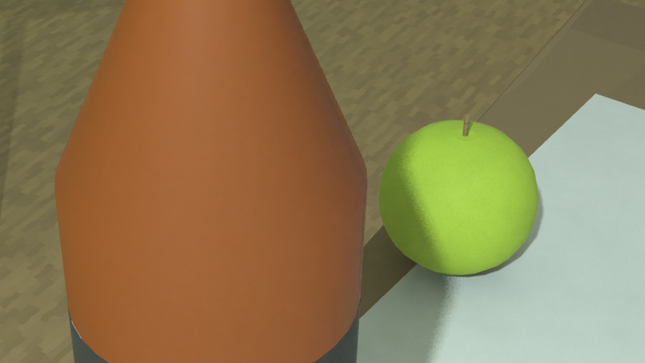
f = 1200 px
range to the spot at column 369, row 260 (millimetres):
572
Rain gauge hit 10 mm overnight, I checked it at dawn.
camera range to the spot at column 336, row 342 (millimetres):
297
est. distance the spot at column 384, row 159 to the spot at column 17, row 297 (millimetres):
604
